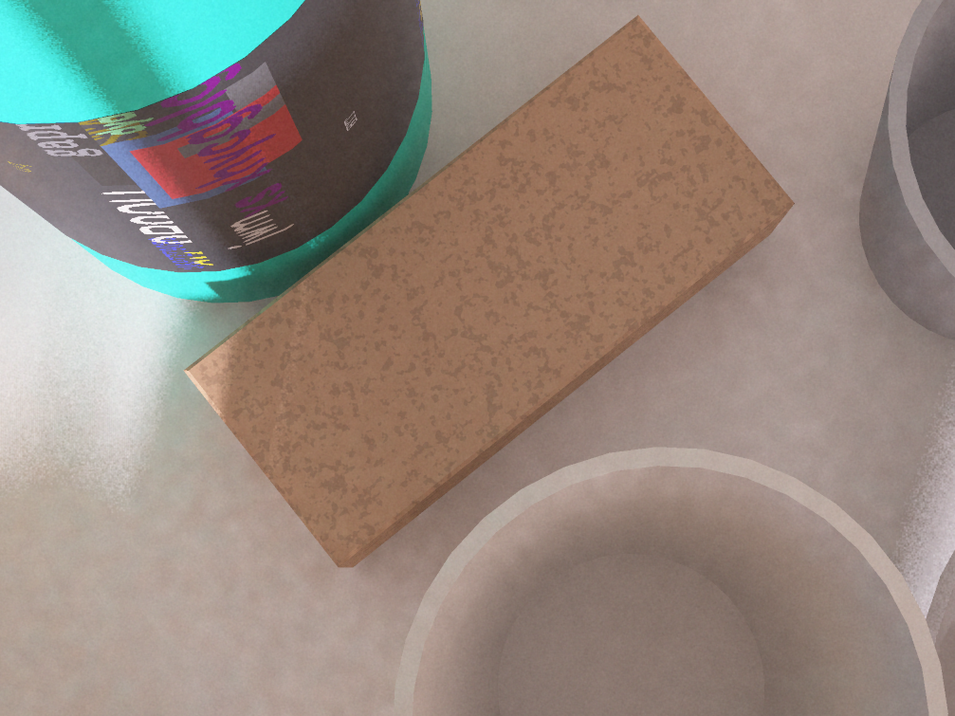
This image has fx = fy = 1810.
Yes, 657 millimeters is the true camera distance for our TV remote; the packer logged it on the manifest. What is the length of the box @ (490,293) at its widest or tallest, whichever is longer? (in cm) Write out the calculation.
Depth ≈ 35.0 cm
Edge pixels: (263, 472), (718, 111)
Span in the image = √((718 − 263)² + (472 − 111)²) = 581 px
Physical span = depth × span in the image ÷ focal length = 35.0 × 581 ÷ 1810 = 11.2 cm
